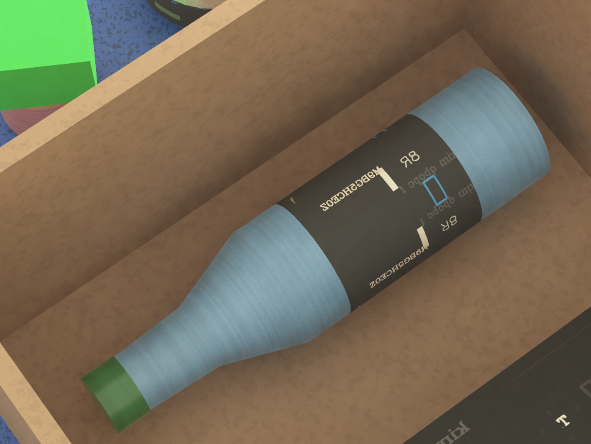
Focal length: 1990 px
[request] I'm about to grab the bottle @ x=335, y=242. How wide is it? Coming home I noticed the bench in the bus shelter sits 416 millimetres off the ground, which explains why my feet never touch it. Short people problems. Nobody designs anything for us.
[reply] I'd estimate 59 millimetres.
